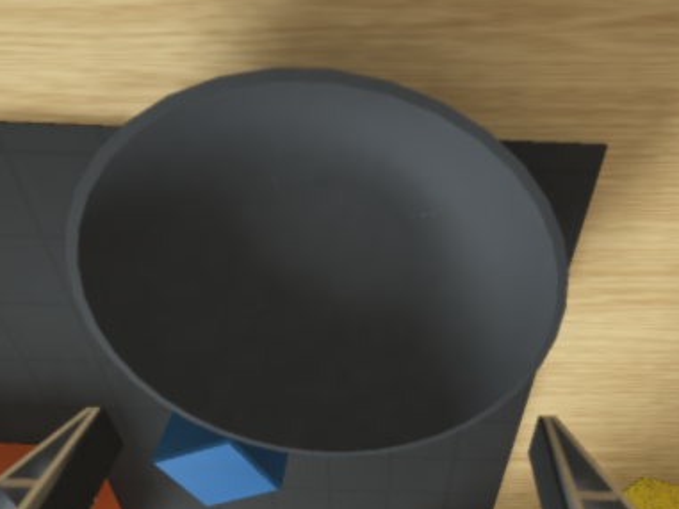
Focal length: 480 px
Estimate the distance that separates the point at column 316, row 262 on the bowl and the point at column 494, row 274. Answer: 63 mm
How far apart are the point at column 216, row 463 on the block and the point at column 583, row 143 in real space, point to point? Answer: That's roughly 179 mm.
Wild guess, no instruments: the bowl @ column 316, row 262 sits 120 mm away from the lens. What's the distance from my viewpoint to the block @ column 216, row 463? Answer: Looks like 194 mm.
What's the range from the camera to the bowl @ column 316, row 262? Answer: It's 175 mm away.
